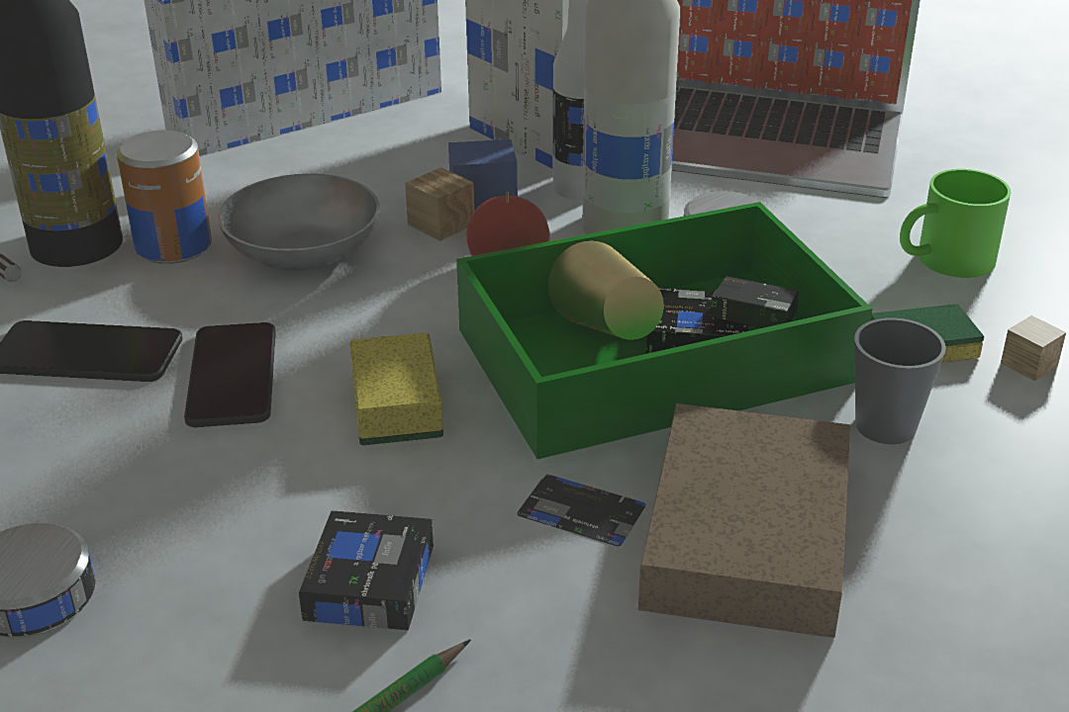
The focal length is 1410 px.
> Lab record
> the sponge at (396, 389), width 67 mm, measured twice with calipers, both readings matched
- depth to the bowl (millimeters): 1418
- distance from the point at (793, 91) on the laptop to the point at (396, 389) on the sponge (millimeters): 741
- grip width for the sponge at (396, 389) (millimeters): 67
